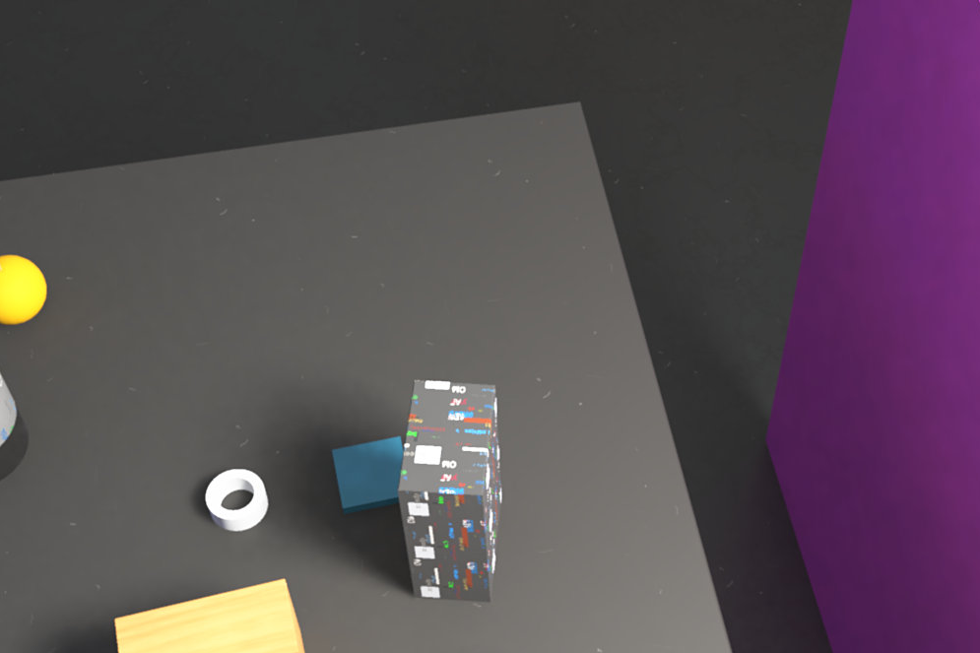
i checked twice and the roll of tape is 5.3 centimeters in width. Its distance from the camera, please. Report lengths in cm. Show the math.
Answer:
Actual span = 5.3 cm (given)
Endpoints: (210, 509), (264, 491)
Span in pixels = √((264 - 210)² + (509 - 491)²) = 57 px
Focal length ≈ 1590 px
Depth = focal length × actual span / span in pixels = 1590 × 5.3 / 57 = 147.8 cm
